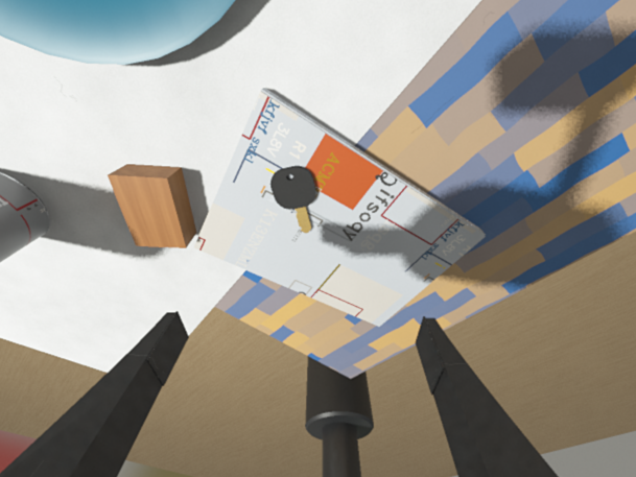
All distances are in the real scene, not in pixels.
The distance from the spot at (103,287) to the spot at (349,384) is 29.8 cm.
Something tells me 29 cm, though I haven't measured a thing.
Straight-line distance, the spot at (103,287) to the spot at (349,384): 29.8 cm.
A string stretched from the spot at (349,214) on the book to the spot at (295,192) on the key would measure 3.9 cm.
